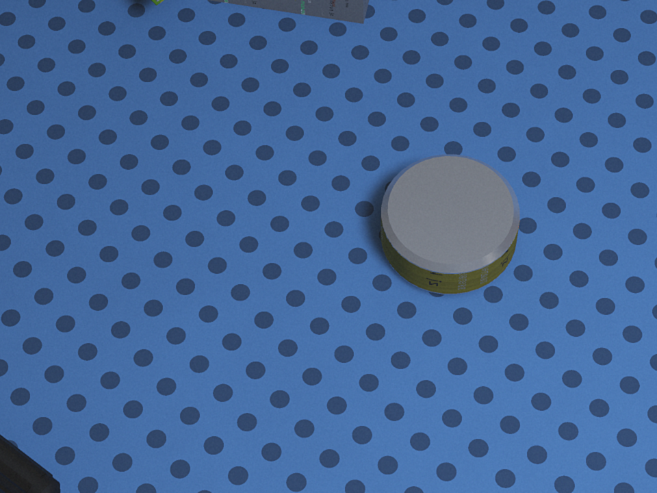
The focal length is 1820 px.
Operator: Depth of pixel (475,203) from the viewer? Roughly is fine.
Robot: 111 cm.
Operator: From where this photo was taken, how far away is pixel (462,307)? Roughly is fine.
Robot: 112 cm.
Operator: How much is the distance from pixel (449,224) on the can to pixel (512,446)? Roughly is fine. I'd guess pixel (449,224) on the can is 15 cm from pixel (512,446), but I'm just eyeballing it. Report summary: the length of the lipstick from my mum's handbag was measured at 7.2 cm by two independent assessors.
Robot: 14 cm.
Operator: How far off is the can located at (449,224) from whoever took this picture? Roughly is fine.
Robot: 111 cm.
